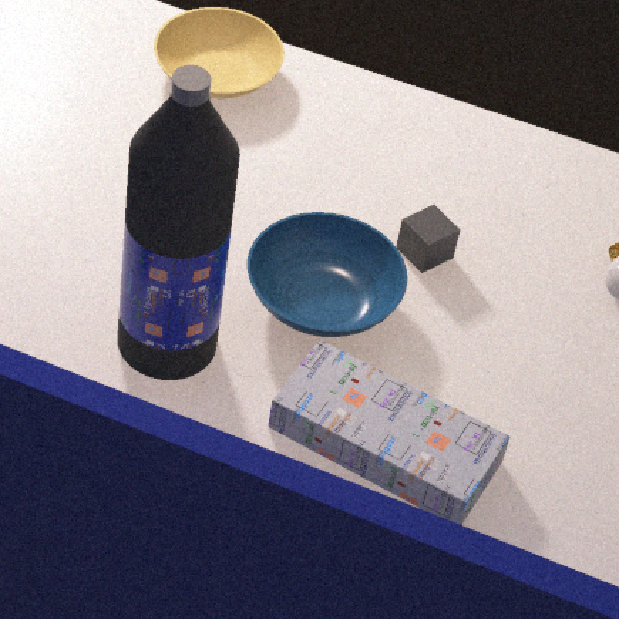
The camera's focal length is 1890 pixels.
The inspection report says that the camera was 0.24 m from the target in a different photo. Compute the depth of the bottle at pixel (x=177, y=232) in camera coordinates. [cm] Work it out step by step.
True size: about 8.5 cm
Edges: (125, 217), (230, 227)
Apparent size = sqrt((230 - 125)^2 + (227 - 217)^2) = 105 px
Distance from the camera = focal length * true size / apparent size = 1890 * 8.5 / 105 = 153.0 cm
